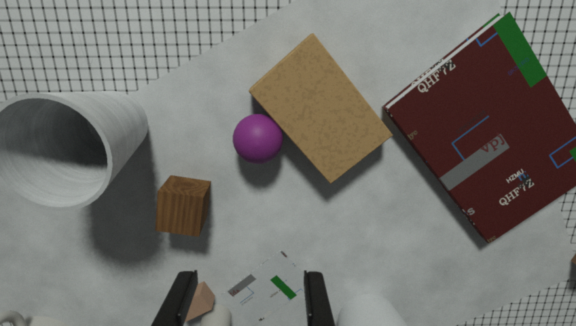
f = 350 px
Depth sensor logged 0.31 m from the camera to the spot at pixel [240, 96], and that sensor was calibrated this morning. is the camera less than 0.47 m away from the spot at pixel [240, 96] yes
